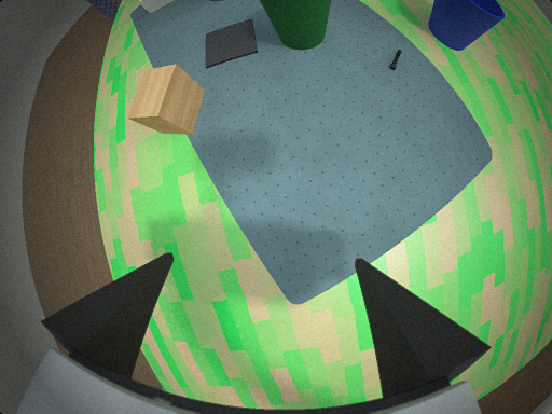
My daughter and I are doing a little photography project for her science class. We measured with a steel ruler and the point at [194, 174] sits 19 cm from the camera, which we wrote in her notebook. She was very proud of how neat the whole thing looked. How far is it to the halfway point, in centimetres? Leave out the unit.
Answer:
9.5
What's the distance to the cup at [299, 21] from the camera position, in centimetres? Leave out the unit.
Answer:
12.4
